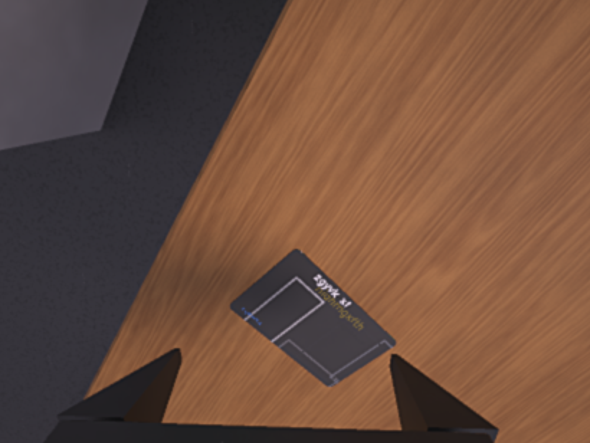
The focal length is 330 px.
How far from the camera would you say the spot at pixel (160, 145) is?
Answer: Maybe 0.824 meters.
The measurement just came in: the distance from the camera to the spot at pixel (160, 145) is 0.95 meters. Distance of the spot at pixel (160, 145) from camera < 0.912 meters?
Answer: no
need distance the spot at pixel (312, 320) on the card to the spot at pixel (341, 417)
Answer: Straight line: 0.097 meters.
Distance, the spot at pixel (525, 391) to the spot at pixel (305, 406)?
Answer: It comes to 0.161 meters.
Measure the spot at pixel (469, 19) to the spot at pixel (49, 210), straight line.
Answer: Straight line: 1.213 meters.
